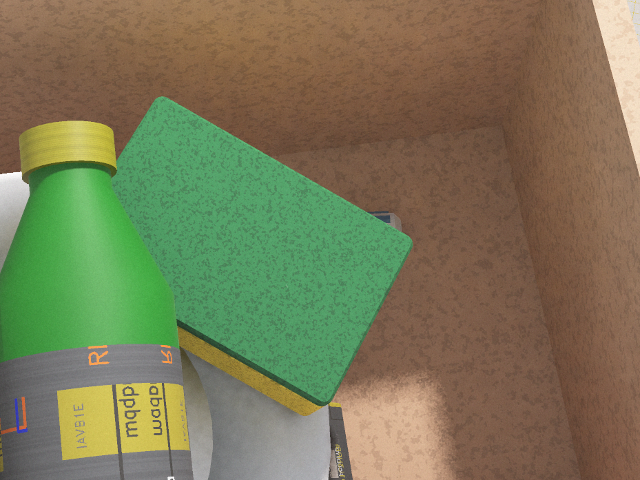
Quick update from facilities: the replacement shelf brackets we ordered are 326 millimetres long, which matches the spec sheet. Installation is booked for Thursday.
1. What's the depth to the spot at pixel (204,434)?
The z-distance from the camera to the spot at pixel (204,434) is 459 millimetres.
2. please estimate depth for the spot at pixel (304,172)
The camera is separated from the spot at pixel (304,172) by 579 millimetres.
